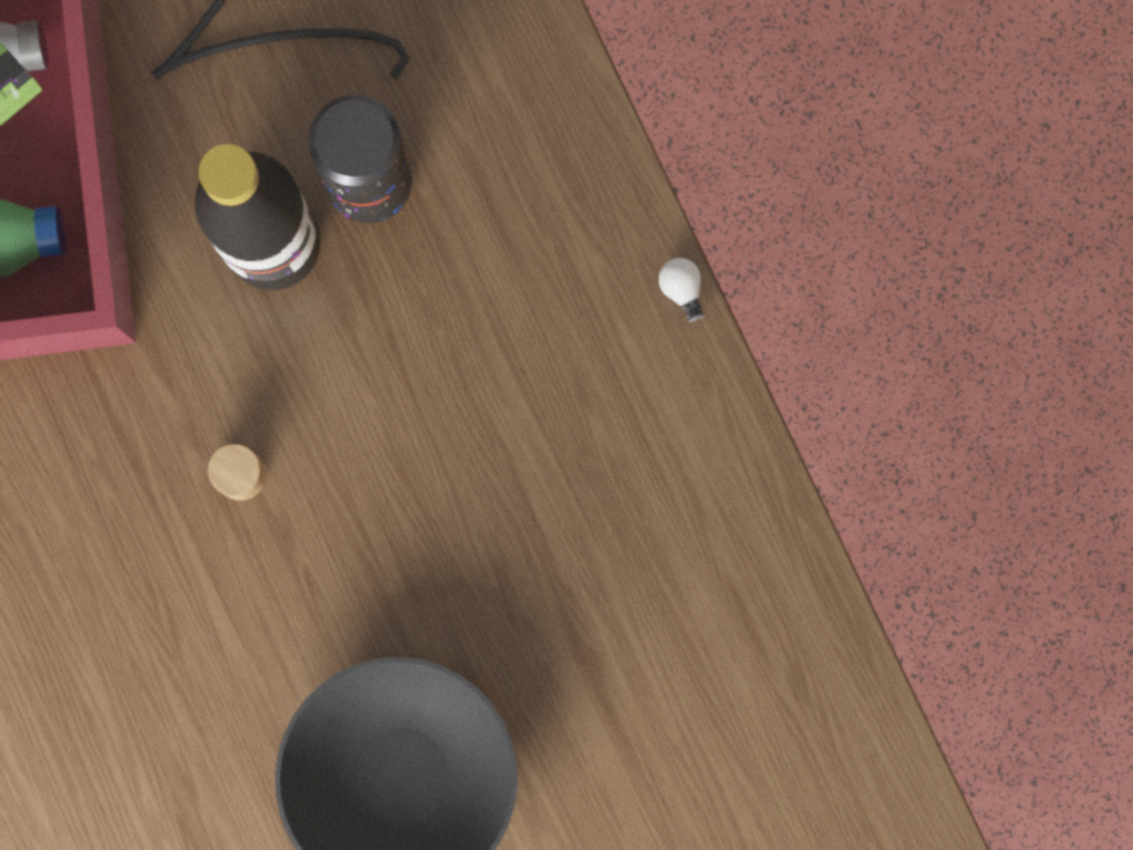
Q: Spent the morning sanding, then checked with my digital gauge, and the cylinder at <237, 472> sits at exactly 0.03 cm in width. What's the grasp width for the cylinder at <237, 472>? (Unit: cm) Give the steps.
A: 0.03 cm can't be right, so I'll go by the picture.
Depth ~ 160.1 cm
Opposite edges: (212, 456), (260, 488)
Span in pixels = sqrt((260 - 212)**2 + (488 - 456)**2) = 58 px
Focal length ~ 2650 px
True span = depth * span in pixels / focal length = 160.1 * 58 / 2650 = 3.5 cm
